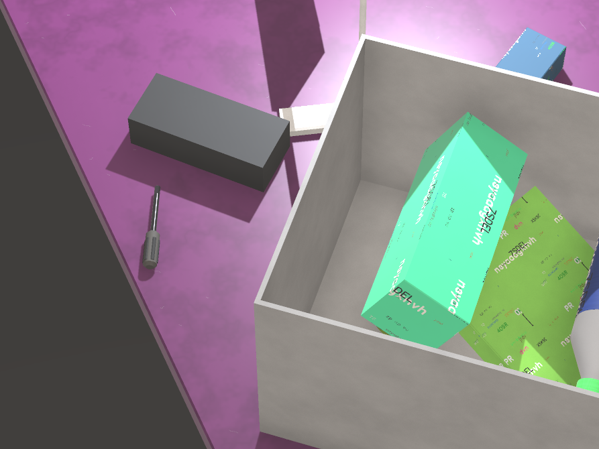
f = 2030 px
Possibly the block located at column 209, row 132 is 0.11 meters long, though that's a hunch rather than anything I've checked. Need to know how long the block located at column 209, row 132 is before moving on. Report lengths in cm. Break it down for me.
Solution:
Distance from the camera ~ 199.8 cm
Endpoints: (136, 104), (282, 158)
Span in the image = sqrt((282 - 136)**2 + (158 - 104)**2) = 156 px
Real span = distance from the camera * span in the image / focal length = 199.8 * 156 / 2030 = 15.4 cm
